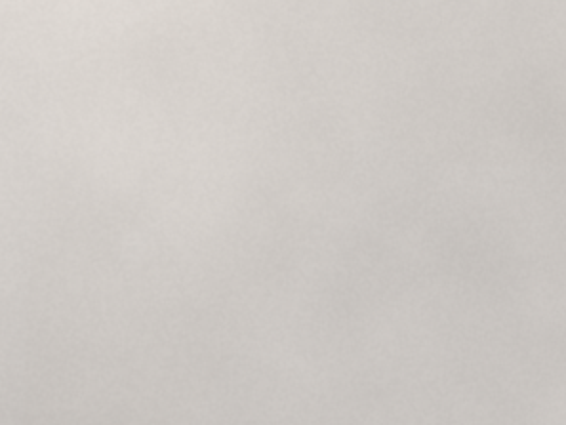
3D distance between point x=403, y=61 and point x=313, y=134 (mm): 20
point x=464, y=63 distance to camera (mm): 167
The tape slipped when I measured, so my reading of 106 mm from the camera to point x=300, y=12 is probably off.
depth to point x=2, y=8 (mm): 164
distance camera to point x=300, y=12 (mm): 166
